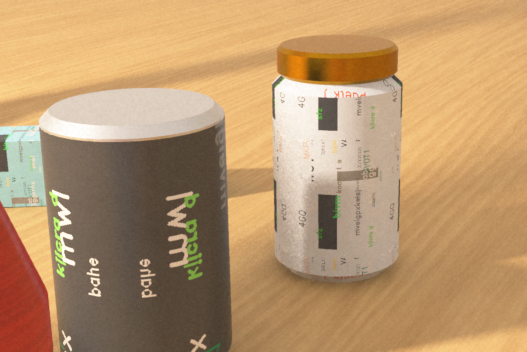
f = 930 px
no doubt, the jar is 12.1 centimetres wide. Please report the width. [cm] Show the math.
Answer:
Real size = 12.1 cm, as given
No estimate is needed, so the answer is 12.1 cm.
